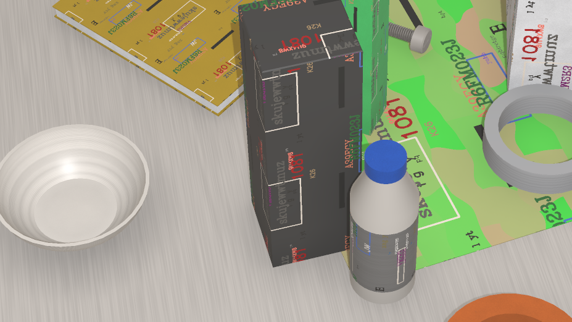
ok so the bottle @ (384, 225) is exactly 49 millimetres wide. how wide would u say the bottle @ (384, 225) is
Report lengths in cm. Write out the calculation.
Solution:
True span = 4.9 cm (your figure)
There's nothing to calculate: the width is 4.9 cm.
